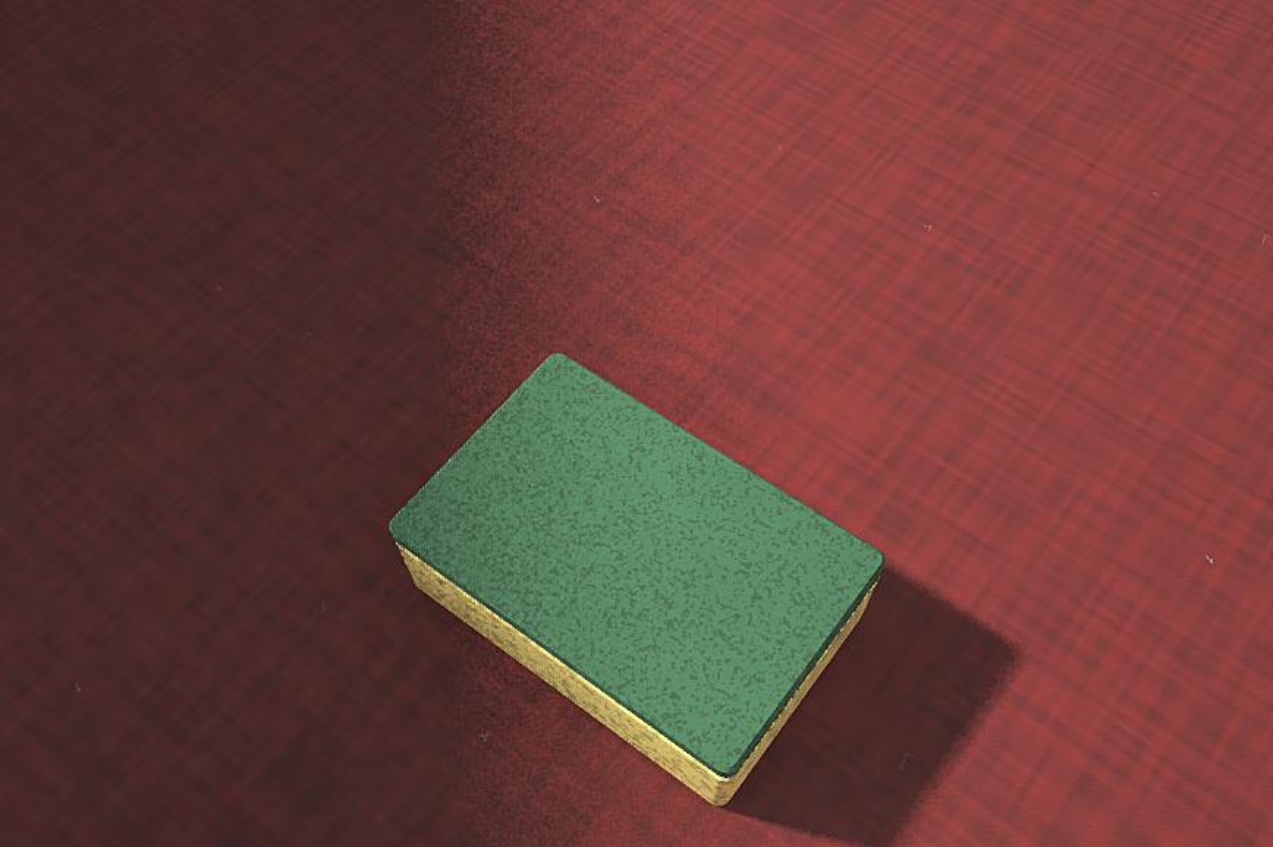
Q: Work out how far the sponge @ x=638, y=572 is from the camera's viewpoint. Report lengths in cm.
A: About 24 cm.
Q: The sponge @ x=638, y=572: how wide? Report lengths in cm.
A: 7 cm wide.
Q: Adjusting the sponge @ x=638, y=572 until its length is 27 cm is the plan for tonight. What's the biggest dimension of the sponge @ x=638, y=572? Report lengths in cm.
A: Estimated 10 cm.
